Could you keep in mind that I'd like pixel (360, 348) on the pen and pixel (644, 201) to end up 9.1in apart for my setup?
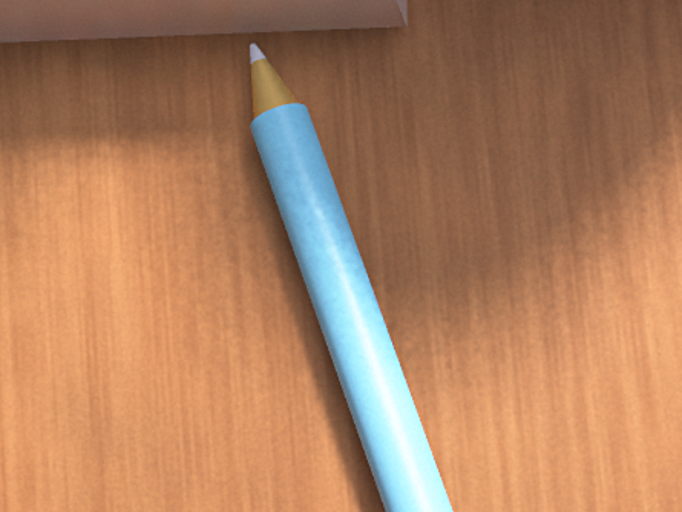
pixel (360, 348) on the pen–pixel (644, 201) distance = 2.1in
